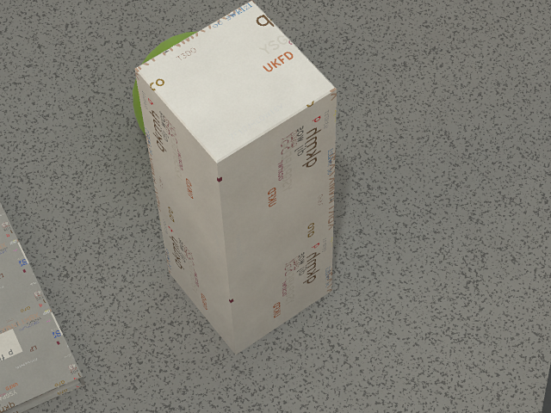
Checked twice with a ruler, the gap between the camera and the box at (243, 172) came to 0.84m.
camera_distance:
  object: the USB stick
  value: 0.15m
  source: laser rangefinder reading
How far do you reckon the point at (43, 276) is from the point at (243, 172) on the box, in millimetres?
270 mm
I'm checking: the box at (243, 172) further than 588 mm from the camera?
Yep
